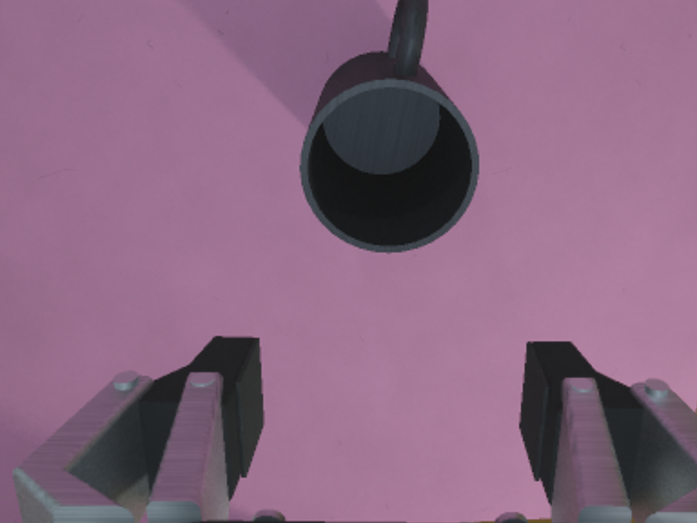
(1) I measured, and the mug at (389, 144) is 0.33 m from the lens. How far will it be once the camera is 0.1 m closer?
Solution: That comes to 0.23 m.
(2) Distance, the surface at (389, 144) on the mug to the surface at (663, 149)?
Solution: 0.153 m
